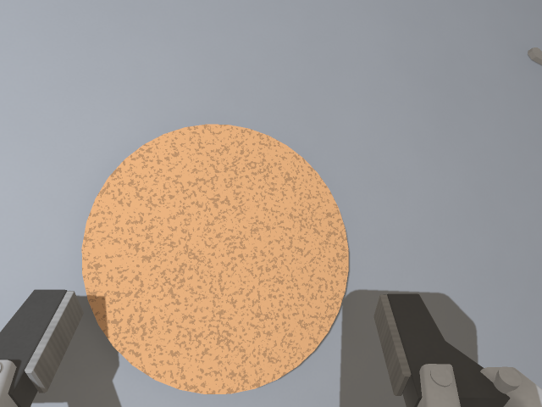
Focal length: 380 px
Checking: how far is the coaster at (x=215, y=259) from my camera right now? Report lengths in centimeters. Relative to the camera, the coaster at (x=215, y=259) sits at a depth of 13.1cm.
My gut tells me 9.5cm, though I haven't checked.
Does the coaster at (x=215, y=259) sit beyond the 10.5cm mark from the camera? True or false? true
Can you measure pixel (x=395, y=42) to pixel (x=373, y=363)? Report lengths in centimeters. A straight line from pixel (x=395, y=42) to pixel (x=373, y=363) would be 14.4cm long.
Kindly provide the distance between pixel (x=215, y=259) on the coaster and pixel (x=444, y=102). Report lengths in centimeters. The vector from pixel (x=215, y=259) on the coaster to pixel (x=444, y=102) has a length of 13.5cm.
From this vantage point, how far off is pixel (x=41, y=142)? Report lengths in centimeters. Along the camera's viewing axis, pixel (x=41, y=142) is 12.6cm out.
